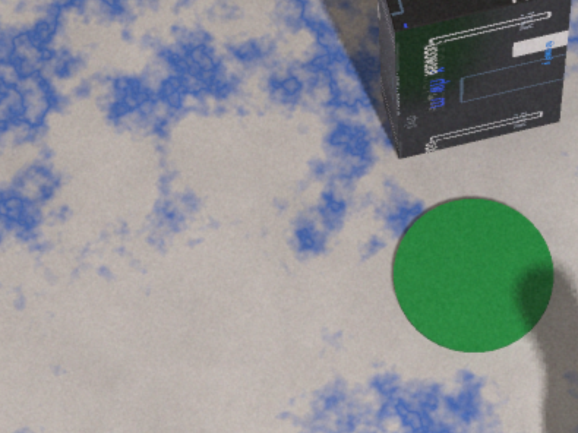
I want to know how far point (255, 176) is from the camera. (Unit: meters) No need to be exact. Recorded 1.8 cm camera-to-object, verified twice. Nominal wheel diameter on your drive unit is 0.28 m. Roughly 1.8 m. The 1.8 cm figure must have the wrong number or unit.
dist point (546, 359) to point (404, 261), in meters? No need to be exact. Approximately 0.1 m.
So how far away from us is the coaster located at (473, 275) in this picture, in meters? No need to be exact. Approximately 1.8 m.
